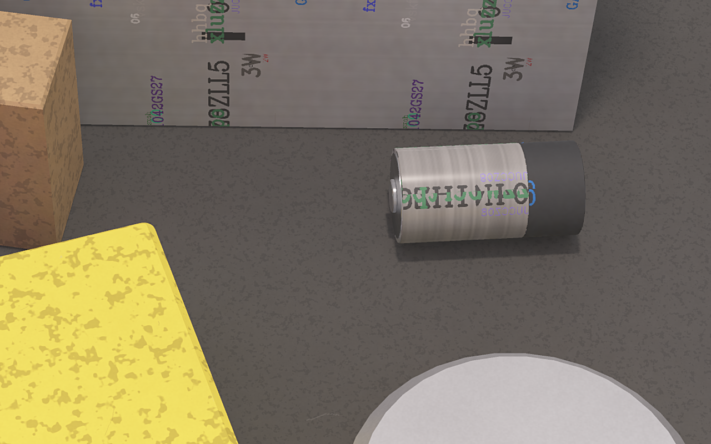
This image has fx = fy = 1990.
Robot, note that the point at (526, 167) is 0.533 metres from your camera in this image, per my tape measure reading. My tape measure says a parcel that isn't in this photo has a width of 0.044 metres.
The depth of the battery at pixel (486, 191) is 0.53 metres.
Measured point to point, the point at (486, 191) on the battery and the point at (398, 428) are 0.09 metres apart.
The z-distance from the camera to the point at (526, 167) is 0.533 metres.
